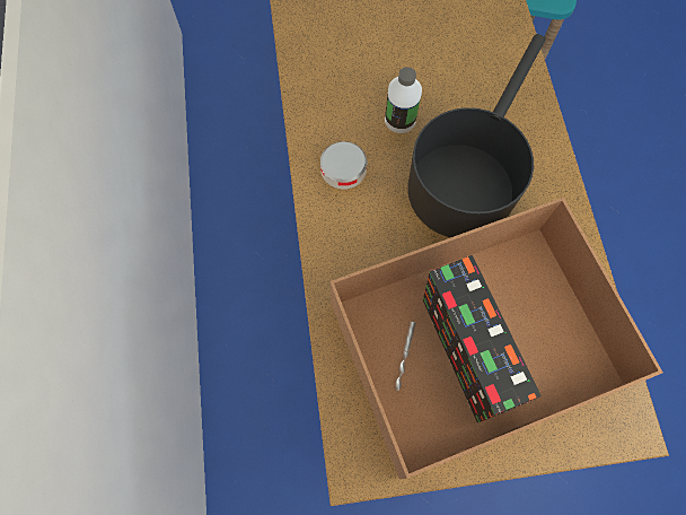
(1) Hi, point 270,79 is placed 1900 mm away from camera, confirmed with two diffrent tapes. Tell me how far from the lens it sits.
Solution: 1900 mm
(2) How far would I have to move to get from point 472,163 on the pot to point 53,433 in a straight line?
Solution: 787 mm
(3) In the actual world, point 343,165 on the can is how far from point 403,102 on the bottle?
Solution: 149 mm
